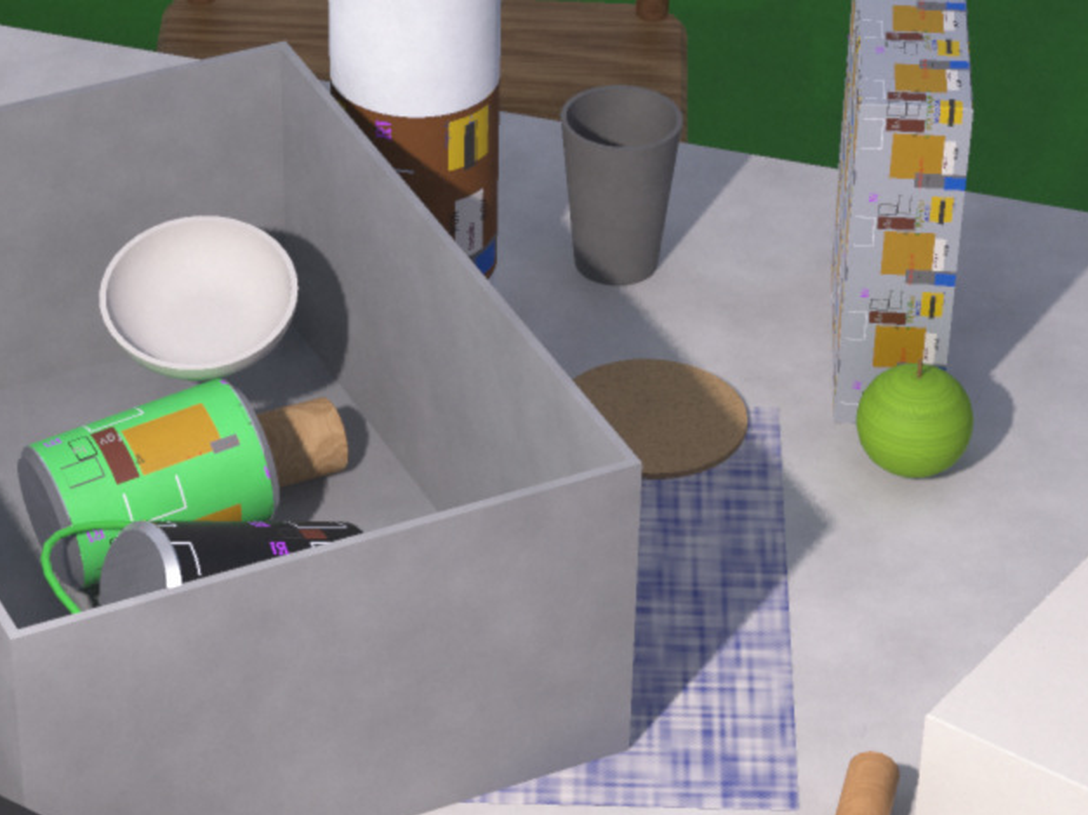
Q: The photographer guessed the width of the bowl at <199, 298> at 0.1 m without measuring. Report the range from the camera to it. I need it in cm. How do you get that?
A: True size ≈ 9.7 cm
Opposite edges: (99, 298), (296, 298)
Size in the image = 296 - 99 = 197 px
Focal length ≈ 4030 px
Depth = focal length × true size / size in the image = 4030 × 9.7 / 197 = 198.4 cm
